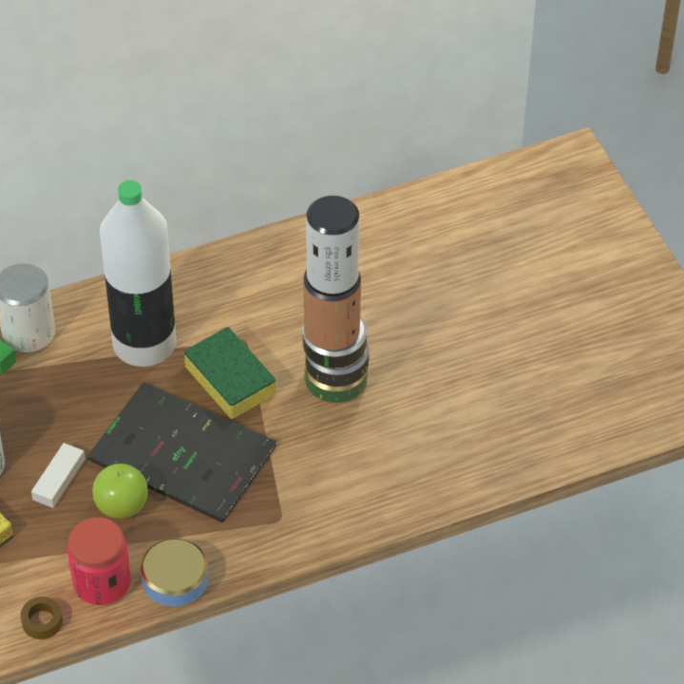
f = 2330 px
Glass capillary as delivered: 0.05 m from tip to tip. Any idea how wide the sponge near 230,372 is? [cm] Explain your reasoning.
Distance ≈ 313.0 cm
Endpoints: (207, 392), (252, 352)
Size in pixels = √((252 − 207)² + (392 − 352)²) = 60 px
Real size = distance × size in pixels ÷ focal length = 313.0 × 60 ÷ 2330 = 8.1 cm
